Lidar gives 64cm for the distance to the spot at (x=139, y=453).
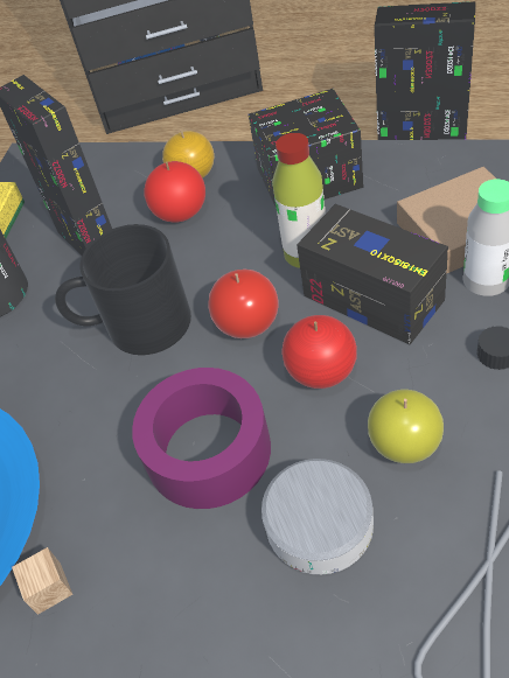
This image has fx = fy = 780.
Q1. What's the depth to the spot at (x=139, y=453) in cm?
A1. 64cm

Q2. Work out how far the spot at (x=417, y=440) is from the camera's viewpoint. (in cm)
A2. 62cm

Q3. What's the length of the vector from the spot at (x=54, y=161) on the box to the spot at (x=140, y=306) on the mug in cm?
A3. 17cm

